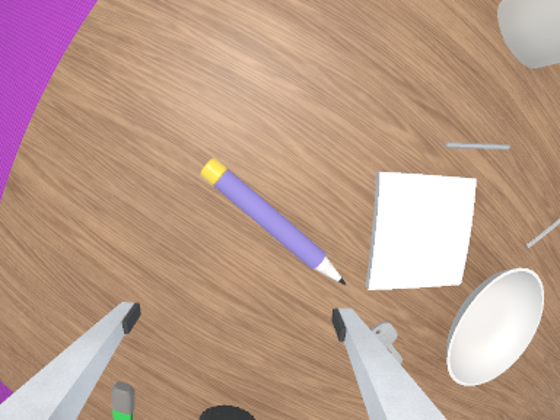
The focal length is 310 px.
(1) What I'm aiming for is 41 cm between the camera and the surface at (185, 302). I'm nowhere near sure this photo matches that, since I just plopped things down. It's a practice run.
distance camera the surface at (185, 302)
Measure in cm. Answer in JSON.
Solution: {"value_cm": 22.8}
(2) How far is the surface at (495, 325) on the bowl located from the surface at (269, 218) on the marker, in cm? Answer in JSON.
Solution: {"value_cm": 25.5}
